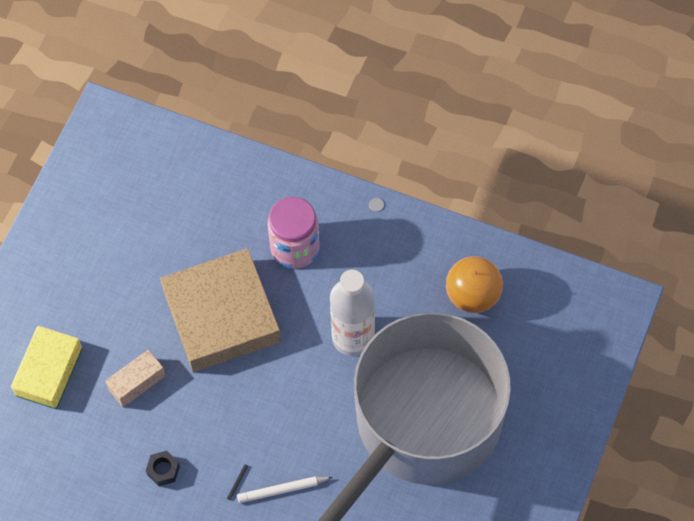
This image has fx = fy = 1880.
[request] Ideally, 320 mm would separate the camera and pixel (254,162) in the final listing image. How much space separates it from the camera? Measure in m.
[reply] roughly 2.67 metres
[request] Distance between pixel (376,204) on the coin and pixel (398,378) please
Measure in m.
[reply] roughly 0.26 metres
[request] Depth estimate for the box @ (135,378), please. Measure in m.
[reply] roughly 2.5 metres
